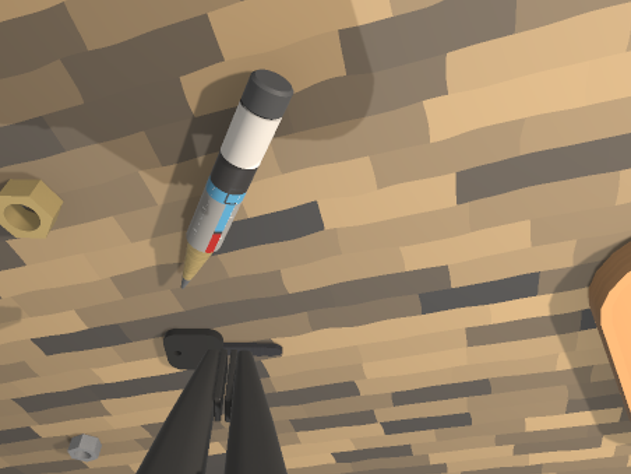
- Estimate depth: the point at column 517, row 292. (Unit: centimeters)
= 21.4
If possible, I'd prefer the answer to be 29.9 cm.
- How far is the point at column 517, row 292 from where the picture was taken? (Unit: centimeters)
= 21.4
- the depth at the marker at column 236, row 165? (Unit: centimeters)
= 15.1
